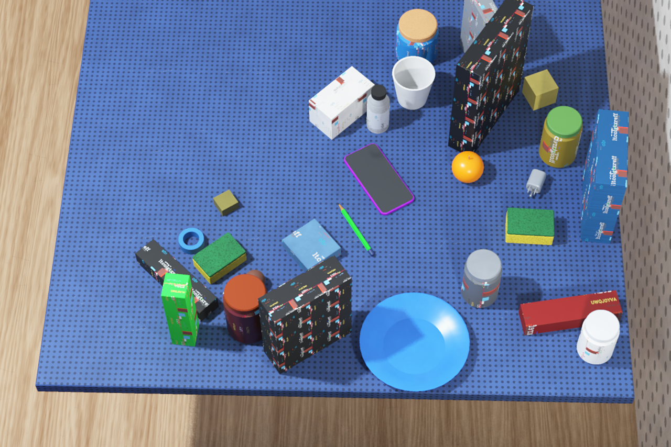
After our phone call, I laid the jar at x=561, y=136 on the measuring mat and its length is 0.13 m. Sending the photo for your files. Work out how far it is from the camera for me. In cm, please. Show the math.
Physical size ≈ 13.0 cm (given)
Edge pixels: (553, 166), (568, 106)
Apparent size = sqrt((568 - 553)^2 + (166 - 106)^2) = 62 px
Focal length ≈ 1470 px
Depth = focal length * physical size / apparent size = 1470 * 13.0 / 62 = 308.2 cm
